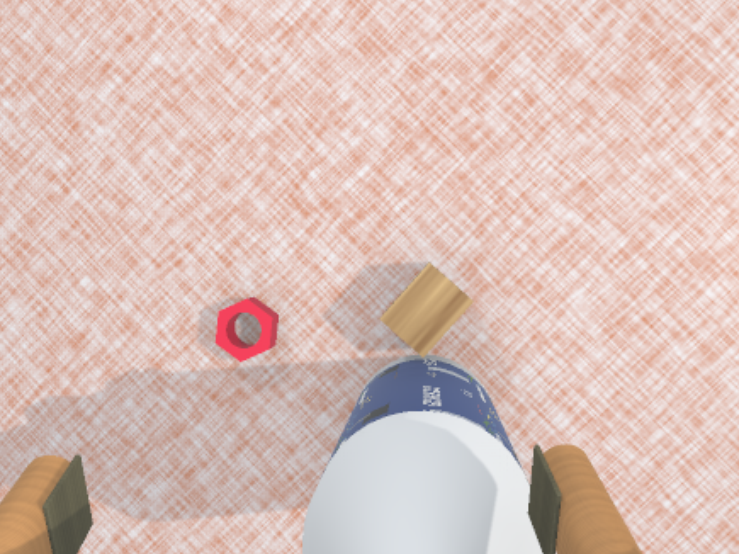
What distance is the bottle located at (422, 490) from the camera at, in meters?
About 0.158 m.
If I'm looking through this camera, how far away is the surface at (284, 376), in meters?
Around 0.311 m.
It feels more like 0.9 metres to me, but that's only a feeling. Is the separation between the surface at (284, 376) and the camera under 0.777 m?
Yep.
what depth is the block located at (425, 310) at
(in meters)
The block located at (425, 310) sits about 0.273 m away.
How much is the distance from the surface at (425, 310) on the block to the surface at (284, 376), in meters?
About 0.082 m apart.
